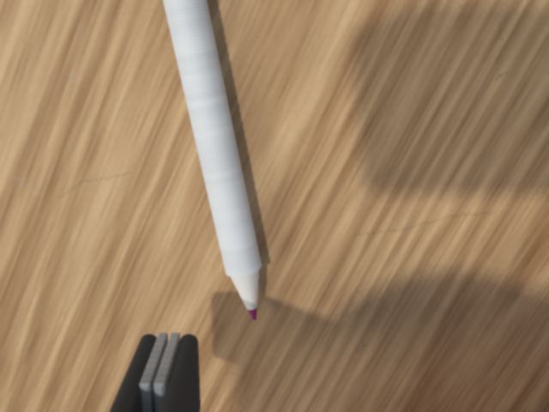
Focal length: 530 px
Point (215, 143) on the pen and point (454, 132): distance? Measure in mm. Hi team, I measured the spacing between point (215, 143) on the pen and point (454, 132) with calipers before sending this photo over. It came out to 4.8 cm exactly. 48 millimeters.
